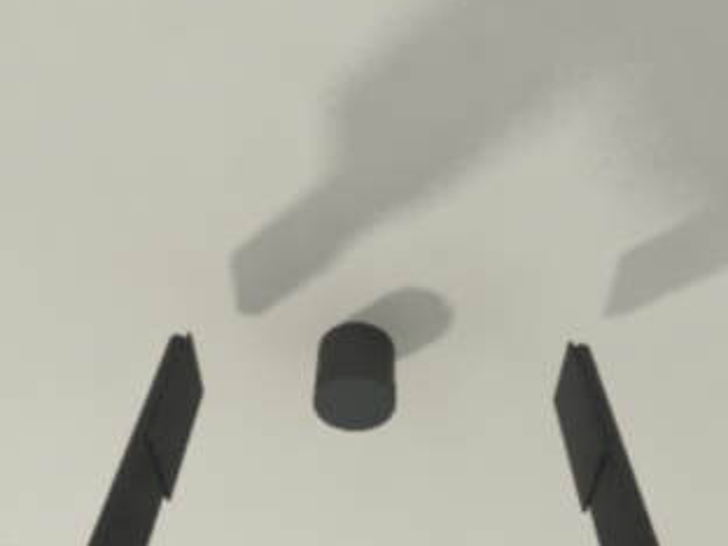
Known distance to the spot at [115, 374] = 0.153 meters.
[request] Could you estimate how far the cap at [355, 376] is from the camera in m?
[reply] 0.129
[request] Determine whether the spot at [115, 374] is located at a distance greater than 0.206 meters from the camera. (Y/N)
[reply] N
